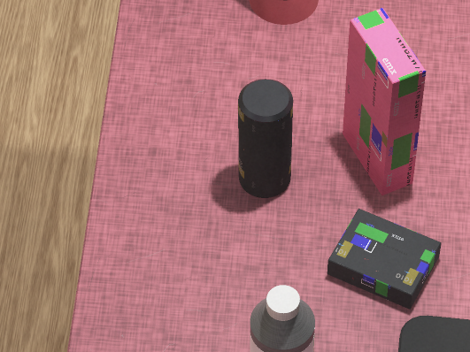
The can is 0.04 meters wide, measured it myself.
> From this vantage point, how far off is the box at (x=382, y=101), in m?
1.45 meters
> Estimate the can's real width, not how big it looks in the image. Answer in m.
0.04 meters
